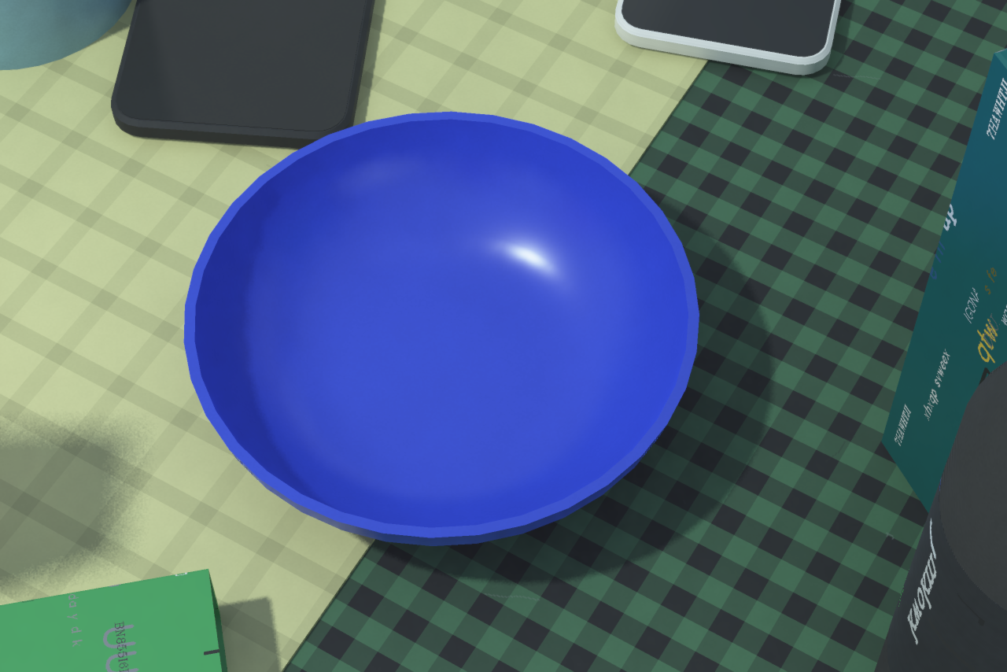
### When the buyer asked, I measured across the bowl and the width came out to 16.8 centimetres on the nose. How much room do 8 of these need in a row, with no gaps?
134.4 centimetres.

